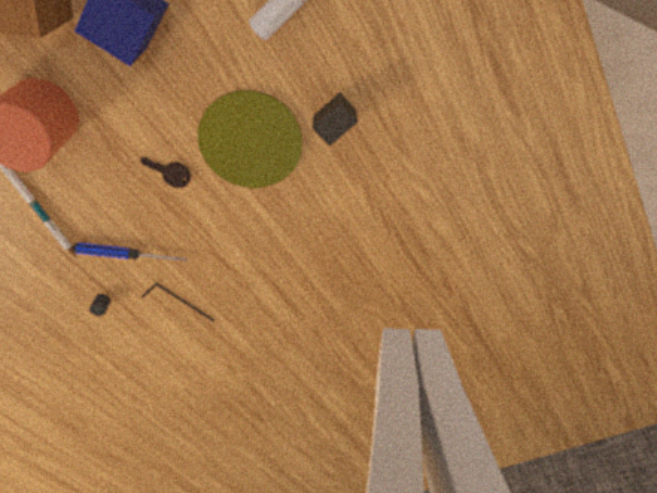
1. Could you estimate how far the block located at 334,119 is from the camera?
Around 40.1 cm
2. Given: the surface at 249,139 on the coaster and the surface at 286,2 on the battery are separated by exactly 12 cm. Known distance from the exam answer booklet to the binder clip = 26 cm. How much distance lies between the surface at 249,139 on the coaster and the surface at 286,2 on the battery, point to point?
12 cm
